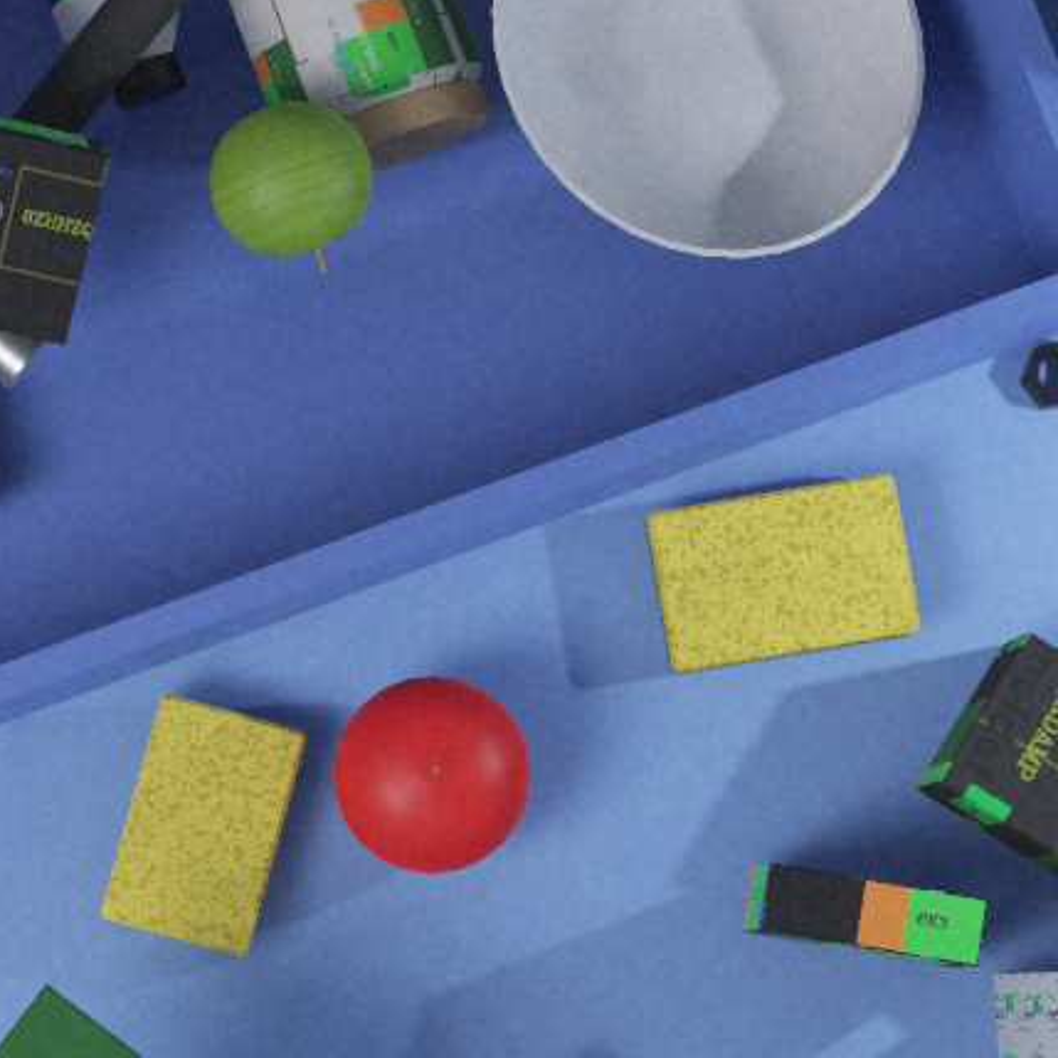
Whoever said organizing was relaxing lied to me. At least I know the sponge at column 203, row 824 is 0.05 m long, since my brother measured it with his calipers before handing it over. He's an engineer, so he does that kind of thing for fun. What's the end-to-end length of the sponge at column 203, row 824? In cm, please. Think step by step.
Real span = 5.0 cm (your figure)
There's nothing to calculate: the length is 5.0 cm.
